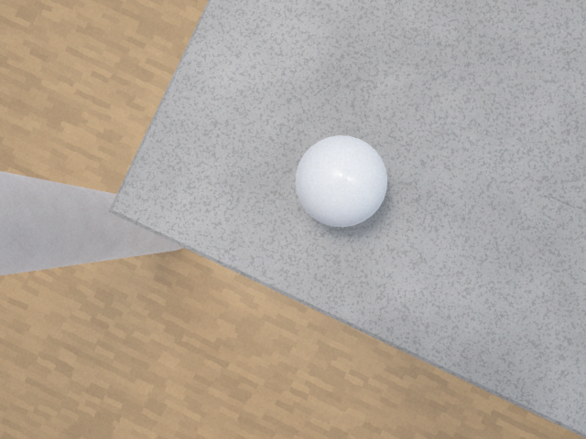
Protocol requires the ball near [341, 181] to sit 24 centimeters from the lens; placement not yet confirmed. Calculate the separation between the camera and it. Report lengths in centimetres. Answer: 19 centimeters
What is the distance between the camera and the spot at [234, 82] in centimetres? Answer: 23.2 centimeters
